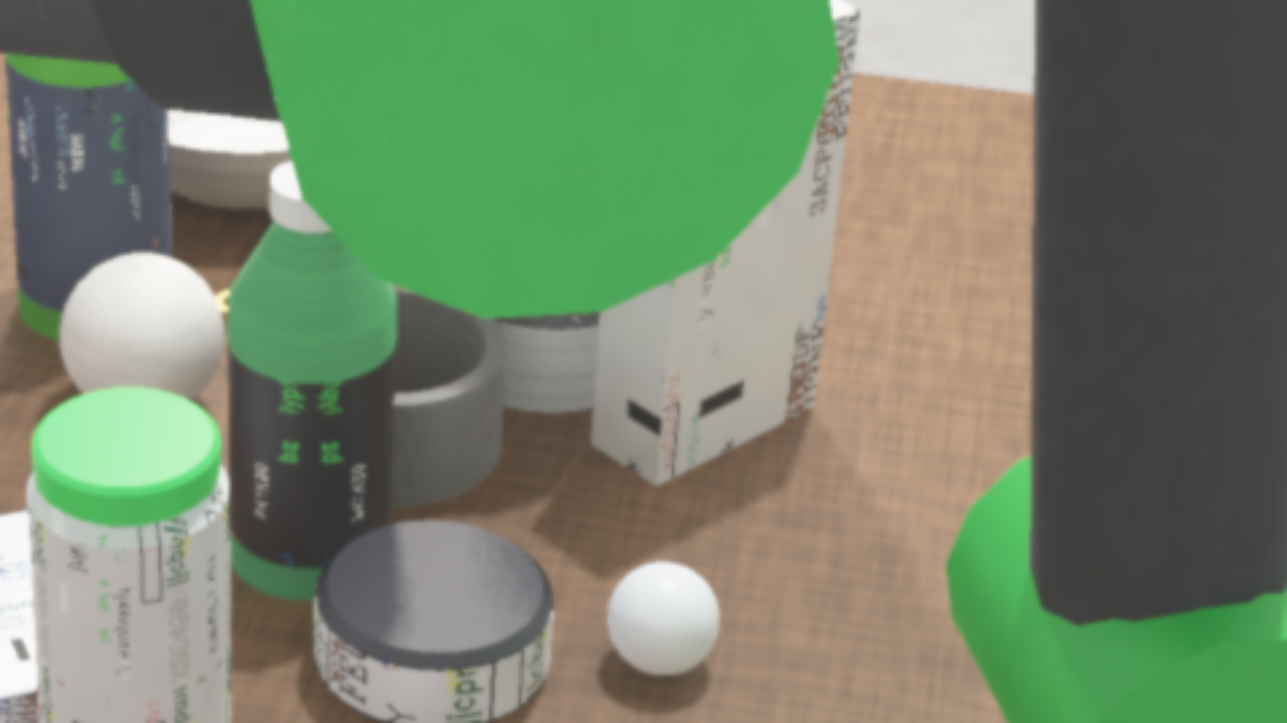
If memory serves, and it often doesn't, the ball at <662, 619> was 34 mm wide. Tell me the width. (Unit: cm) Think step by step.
Distance ~ 99.4 cm
Edges: (608, 619), (718, 619)
Apparent size = 718 - 608 = 110 px
Focal length ~ 2810 px
Real size = distance * apparent size / focal length = 99.4 * 110 / 2810 = 3.9 cm
